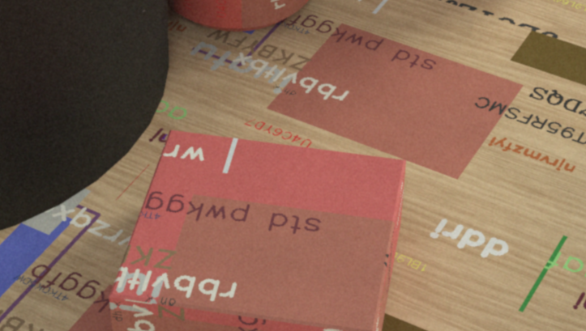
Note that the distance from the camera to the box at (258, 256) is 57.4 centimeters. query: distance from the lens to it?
57.4 centimeters
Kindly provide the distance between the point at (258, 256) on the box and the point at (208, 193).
about 4.1 centimeters
